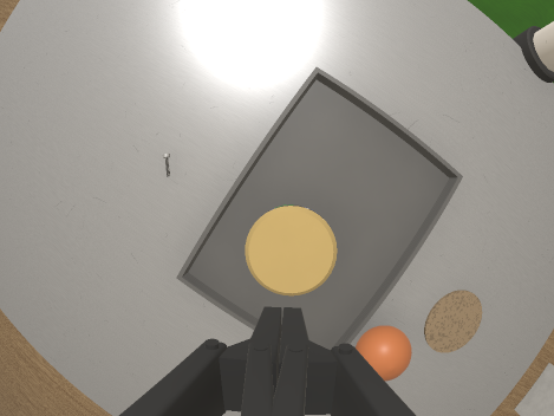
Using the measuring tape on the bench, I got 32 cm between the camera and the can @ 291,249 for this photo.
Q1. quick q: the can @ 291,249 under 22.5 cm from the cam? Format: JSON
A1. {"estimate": false}

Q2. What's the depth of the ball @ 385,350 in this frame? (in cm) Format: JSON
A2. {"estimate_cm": 29.8}

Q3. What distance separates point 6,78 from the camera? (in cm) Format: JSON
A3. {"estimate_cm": 38.4}

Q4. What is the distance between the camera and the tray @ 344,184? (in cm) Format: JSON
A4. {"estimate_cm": 35.6}

